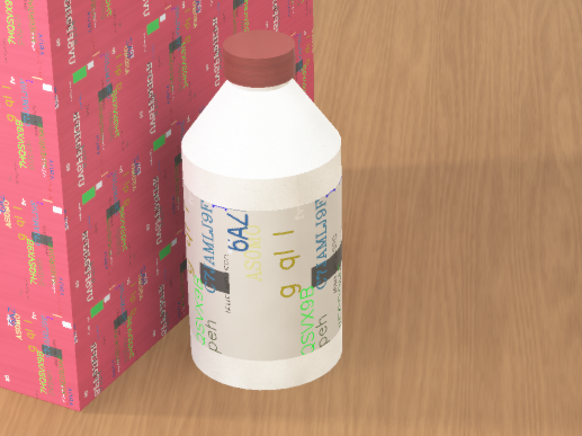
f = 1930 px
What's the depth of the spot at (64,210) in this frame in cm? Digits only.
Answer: 78.2
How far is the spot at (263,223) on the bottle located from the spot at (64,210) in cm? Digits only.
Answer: 8.3
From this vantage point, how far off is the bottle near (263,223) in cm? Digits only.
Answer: 80.2
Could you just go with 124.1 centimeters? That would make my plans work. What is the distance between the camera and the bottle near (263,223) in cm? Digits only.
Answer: 80.2
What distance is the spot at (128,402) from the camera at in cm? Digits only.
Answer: 83.5
